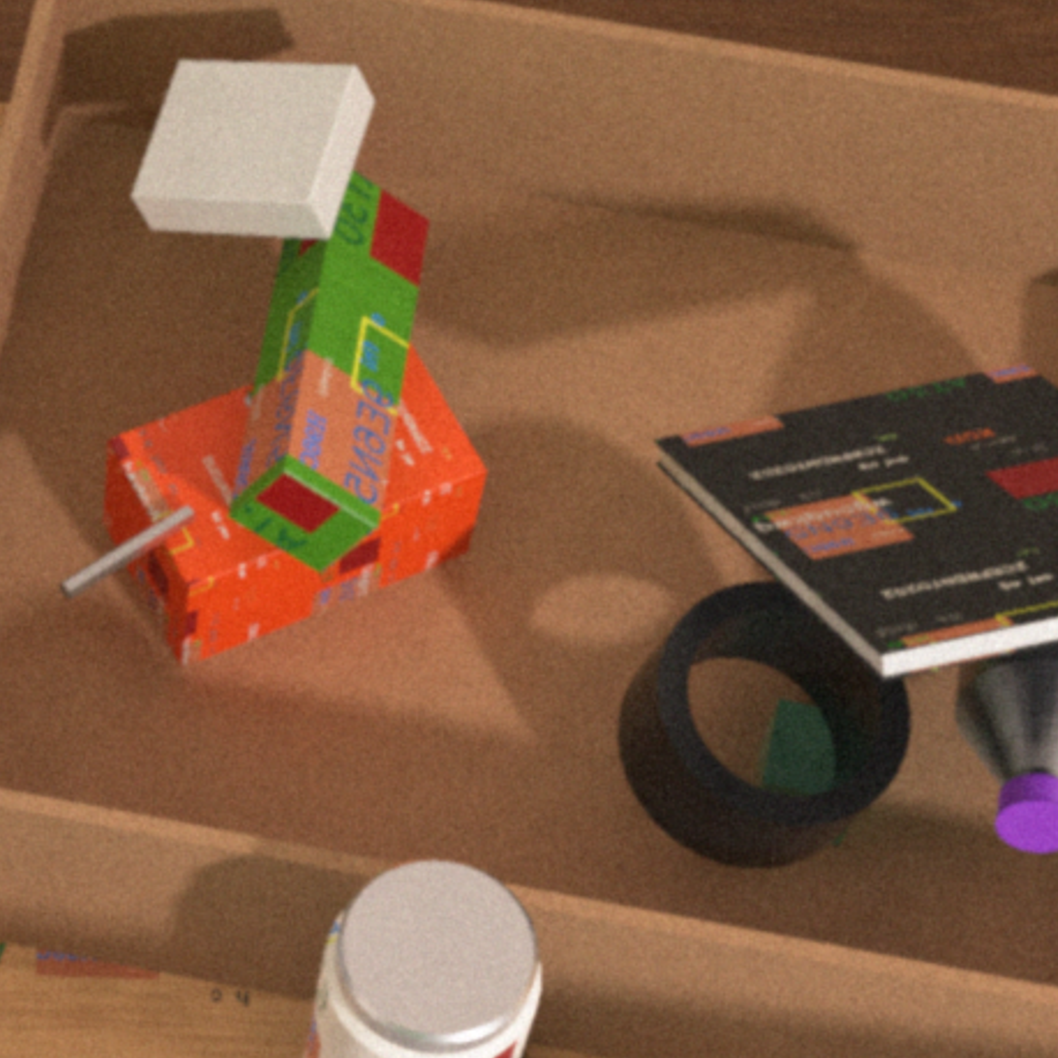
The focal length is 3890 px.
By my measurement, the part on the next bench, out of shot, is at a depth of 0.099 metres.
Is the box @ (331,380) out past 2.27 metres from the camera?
No.
